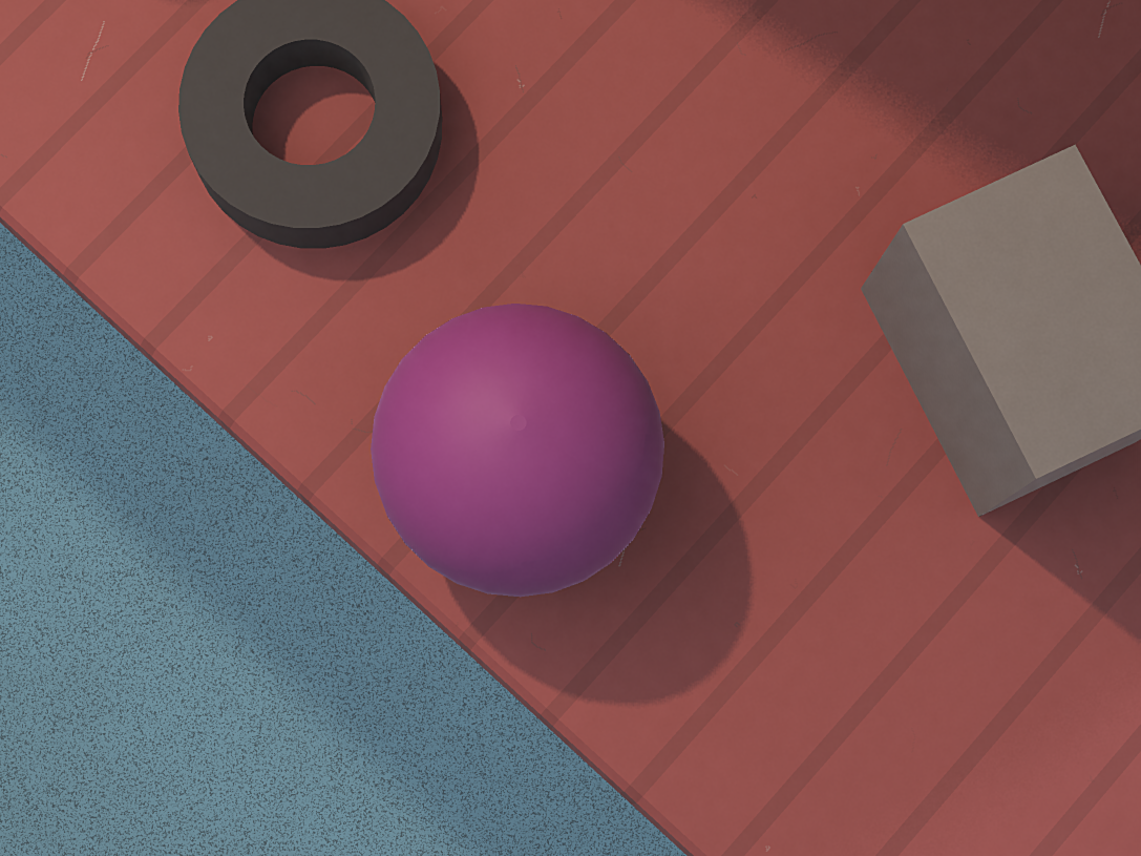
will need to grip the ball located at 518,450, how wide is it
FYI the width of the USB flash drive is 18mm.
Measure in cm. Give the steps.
Depth ≈ 48.6 cm
Edge pixels: (381, 499), (654, 400)
Apparent size = sqrt((654 - 381)^2 + (499 - 400)^2) = 290 px
Focal length ≈ 2190 px
Actual size = depth * apparent size / focal length = 48.6 * 290 / 2190 = 6.4 cm
